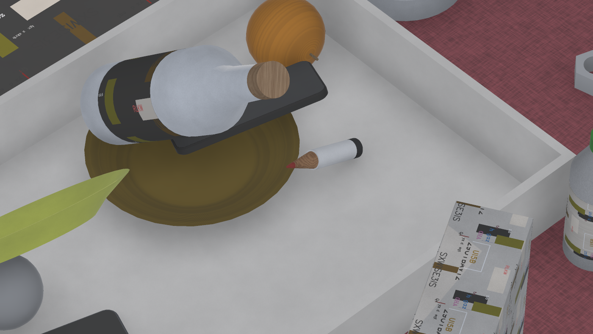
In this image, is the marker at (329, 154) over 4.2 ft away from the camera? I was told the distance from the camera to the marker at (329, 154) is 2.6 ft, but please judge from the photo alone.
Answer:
yes
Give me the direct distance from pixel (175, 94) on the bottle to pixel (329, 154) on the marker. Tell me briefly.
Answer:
Around 0.6 ft, point to point.
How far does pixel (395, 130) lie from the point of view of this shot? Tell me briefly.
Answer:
Close to 6.7 ft.
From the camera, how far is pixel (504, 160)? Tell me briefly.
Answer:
Somewhere near 6.6 ft.
